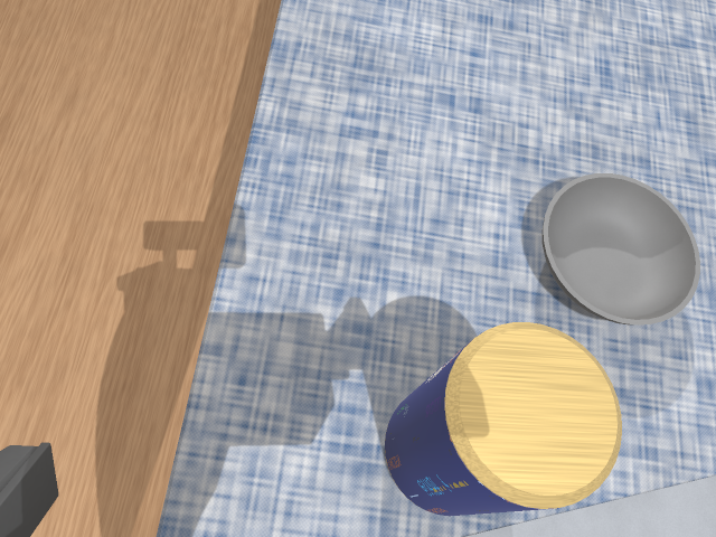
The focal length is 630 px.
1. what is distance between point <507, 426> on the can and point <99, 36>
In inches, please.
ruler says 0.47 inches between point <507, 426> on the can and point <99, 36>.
Roughly 50.2 inches. The 0.47 inches figure must have the wrong number or unit.
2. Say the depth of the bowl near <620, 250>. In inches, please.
roughly 15.5 inches
